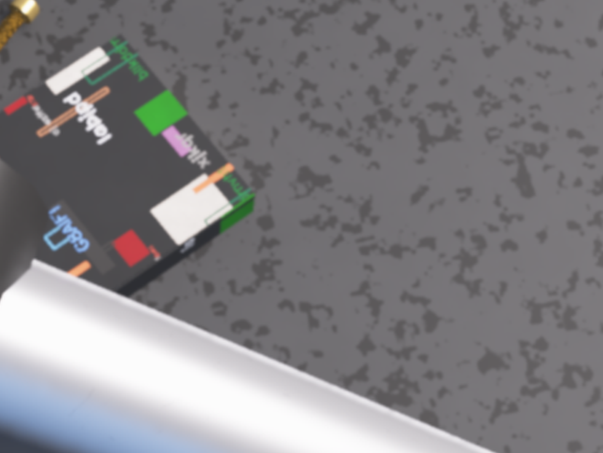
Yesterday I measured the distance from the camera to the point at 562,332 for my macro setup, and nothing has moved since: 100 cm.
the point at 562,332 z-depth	100 cm
